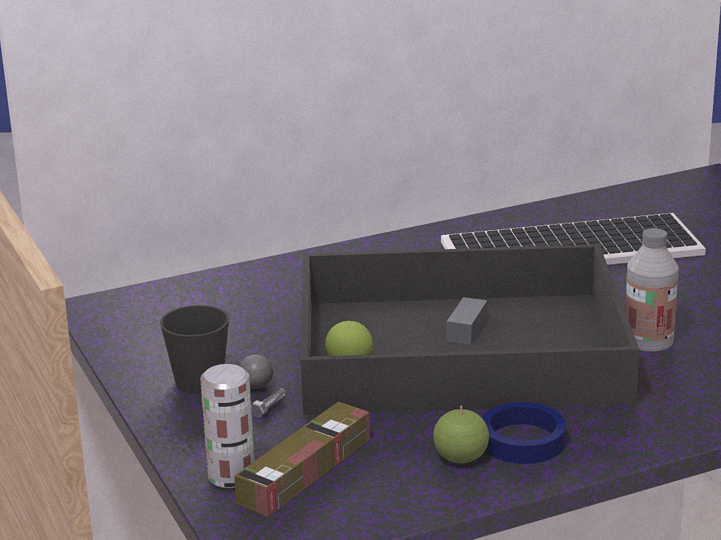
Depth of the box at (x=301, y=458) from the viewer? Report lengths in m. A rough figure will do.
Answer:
1.8 m
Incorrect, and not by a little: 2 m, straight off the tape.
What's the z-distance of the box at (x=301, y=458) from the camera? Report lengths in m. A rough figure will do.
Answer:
2 m
